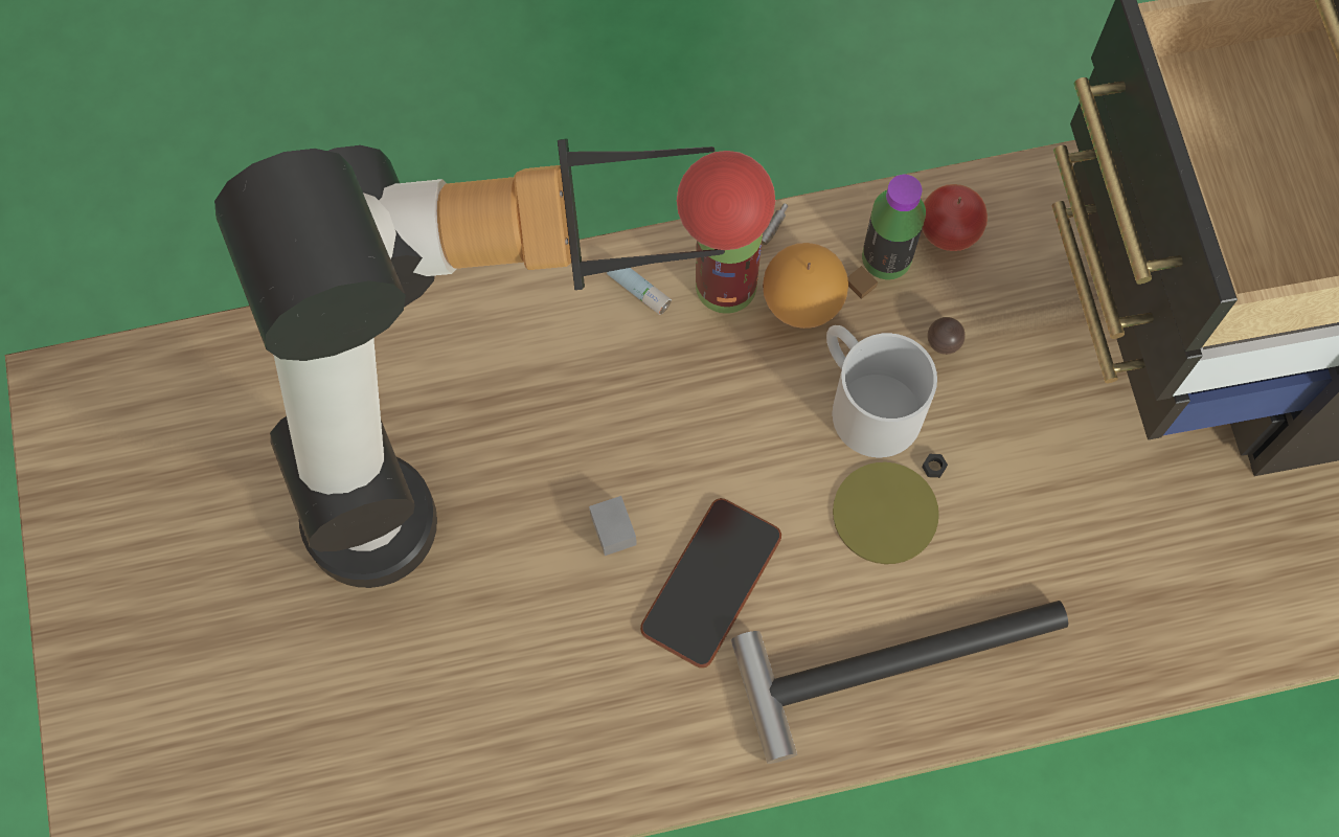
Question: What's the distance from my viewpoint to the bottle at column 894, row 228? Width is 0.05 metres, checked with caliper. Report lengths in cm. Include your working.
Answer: Real size = 5.0 cm (your figure)
Edges: (870, 219), (919, 233)
Apparent size = sqrt((919 - 870)^2 + (233 - 219)^2) = 51 px
Focal length ≈ 1700 px
Depth = focal length * real size / apparent size = 1700 * 5.0 / 51 = 166.7 cm
